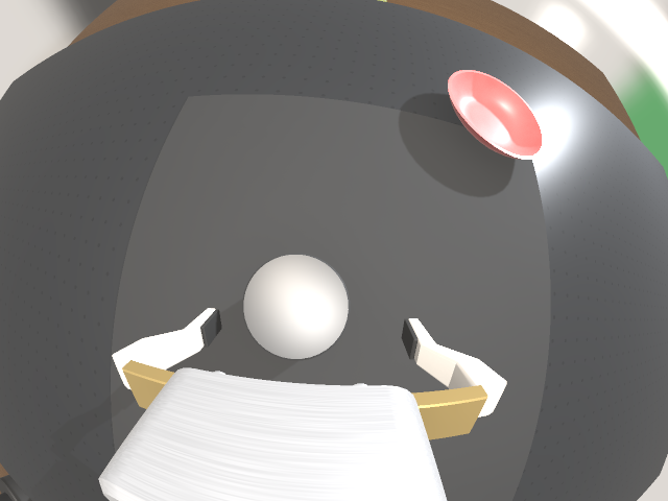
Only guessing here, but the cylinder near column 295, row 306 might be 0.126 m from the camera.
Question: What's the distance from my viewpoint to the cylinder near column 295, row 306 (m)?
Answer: The camera is 0.104 m from the cylinder near column 295, row 306.

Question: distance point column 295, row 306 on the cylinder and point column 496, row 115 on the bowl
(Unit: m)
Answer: I get 0.231 m.

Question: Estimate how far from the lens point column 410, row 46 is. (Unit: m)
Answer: 0.209 m or so.

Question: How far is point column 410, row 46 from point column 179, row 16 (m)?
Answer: Straight line: 0.32 m.

